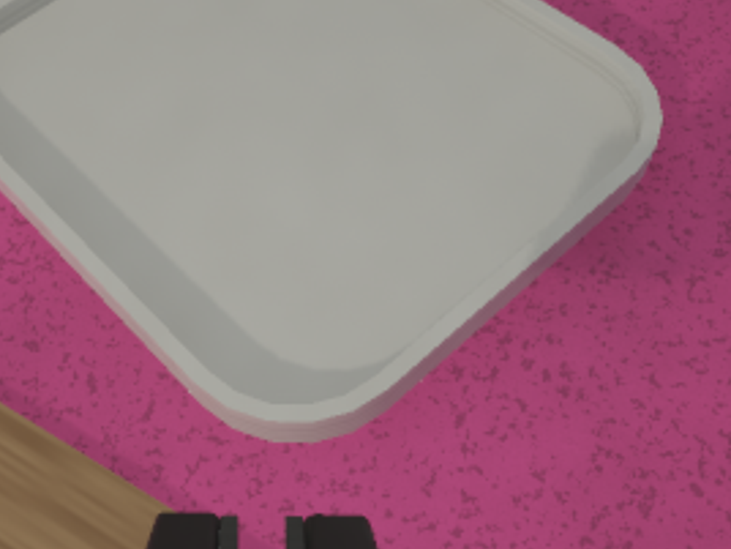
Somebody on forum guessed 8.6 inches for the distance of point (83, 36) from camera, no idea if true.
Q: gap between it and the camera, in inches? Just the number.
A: 9.7
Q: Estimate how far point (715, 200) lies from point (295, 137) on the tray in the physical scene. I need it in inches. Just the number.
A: 3.8
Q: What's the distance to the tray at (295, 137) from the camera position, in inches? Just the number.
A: 9
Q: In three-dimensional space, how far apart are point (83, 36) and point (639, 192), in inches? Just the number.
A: 5.8
